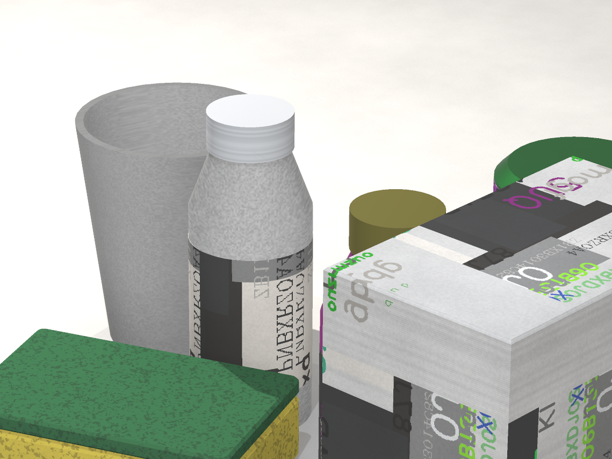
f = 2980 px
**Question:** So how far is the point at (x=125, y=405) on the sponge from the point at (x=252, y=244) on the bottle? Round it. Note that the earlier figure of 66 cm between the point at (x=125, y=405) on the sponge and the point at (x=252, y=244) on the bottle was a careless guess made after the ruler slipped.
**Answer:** About 7 cm.

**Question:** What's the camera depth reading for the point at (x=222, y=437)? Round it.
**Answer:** About 97 cm.

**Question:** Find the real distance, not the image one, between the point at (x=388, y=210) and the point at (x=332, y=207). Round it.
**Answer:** About 29 cm.

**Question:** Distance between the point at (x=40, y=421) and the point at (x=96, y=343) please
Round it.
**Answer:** About 6 cm.

